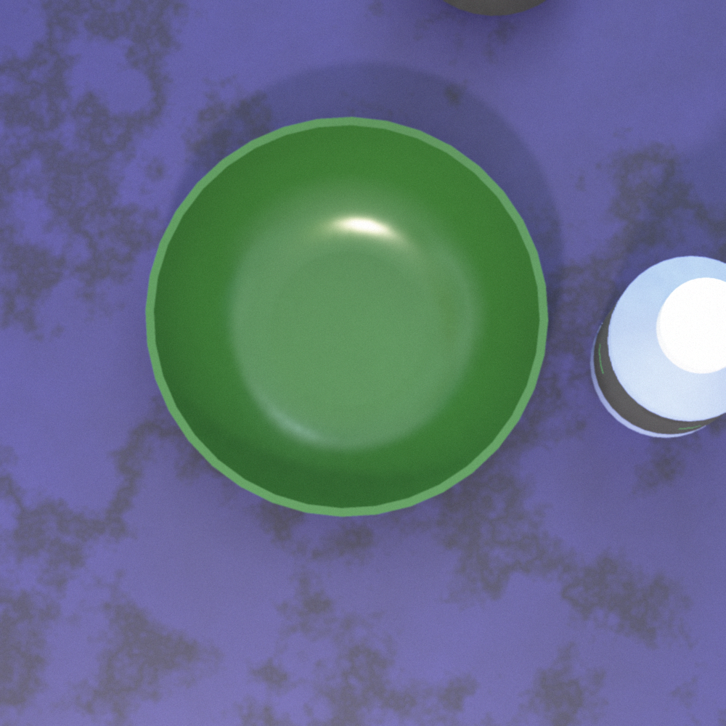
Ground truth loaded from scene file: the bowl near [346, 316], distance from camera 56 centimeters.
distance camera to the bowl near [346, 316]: 56 centimeters
